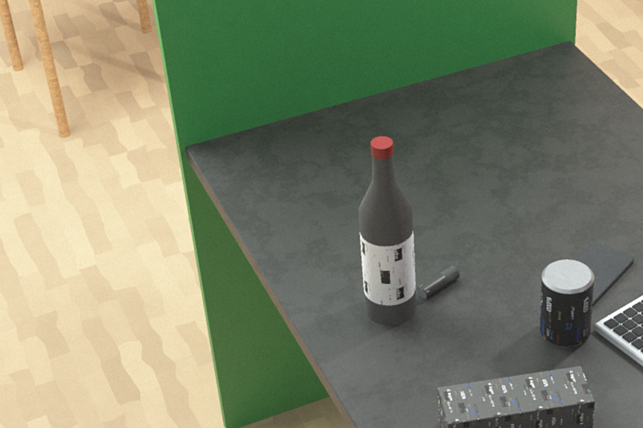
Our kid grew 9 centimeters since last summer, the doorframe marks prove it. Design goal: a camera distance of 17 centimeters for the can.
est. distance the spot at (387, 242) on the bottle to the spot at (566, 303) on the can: 27 centimeters
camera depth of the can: 203 centimeters
